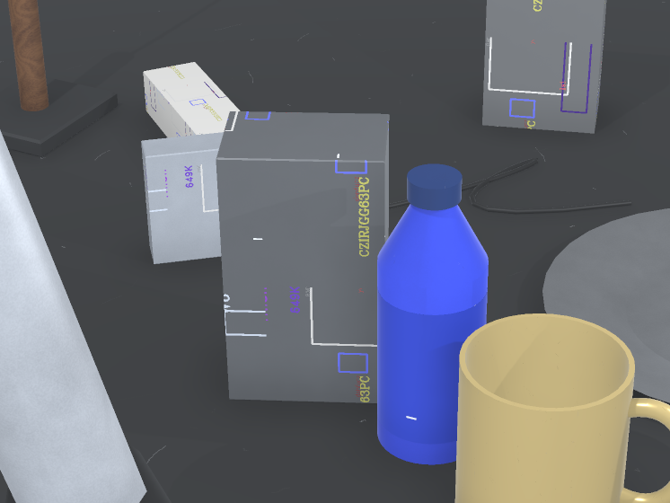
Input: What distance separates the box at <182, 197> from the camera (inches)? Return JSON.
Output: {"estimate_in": 44.2}
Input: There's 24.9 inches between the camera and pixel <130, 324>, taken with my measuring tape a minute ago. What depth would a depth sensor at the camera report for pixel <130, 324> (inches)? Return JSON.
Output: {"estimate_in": 24.9}
